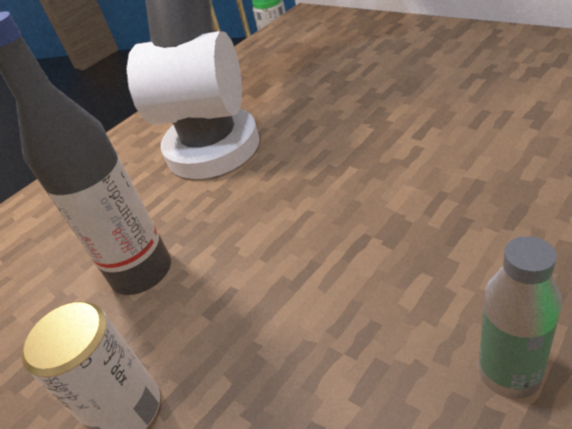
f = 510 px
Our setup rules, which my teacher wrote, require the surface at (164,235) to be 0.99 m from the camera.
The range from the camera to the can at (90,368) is 0.372 m.
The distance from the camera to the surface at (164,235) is 0.633 m.
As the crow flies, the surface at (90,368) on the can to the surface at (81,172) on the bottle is 0.18 m.
